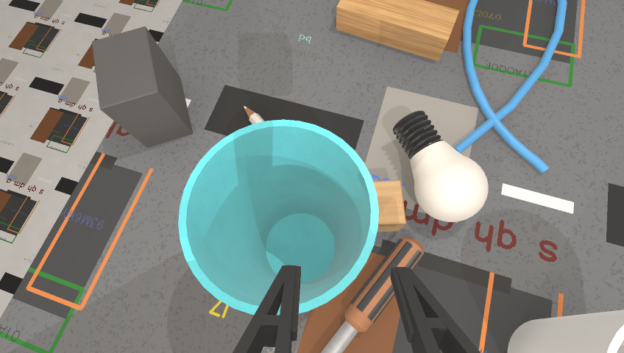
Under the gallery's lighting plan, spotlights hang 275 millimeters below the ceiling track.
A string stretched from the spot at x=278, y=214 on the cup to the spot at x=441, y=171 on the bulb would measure 107 millimeters.
